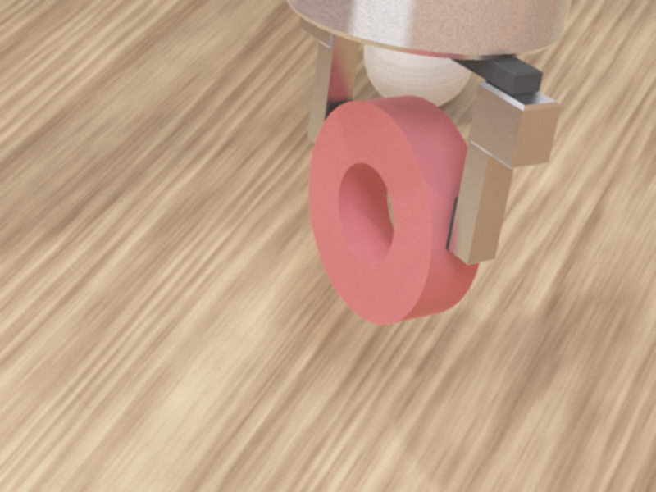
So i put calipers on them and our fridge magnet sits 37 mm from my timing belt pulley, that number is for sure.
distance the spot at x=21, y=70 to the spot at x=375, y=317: 333 mm.
